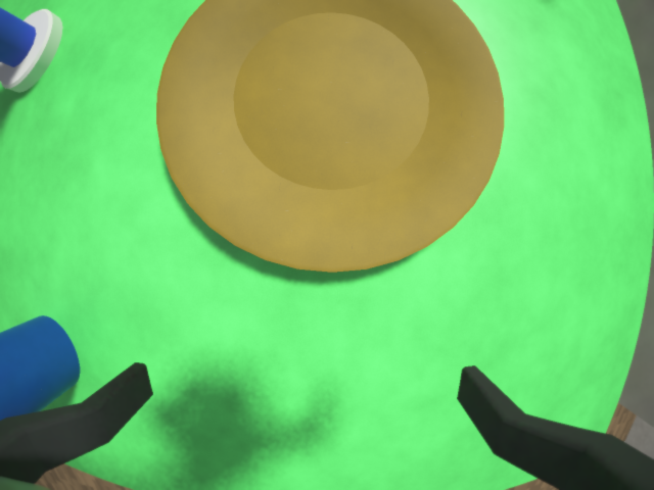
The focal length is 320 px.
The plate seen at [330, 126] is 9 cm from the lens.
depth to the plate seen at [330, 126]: 9 cm.
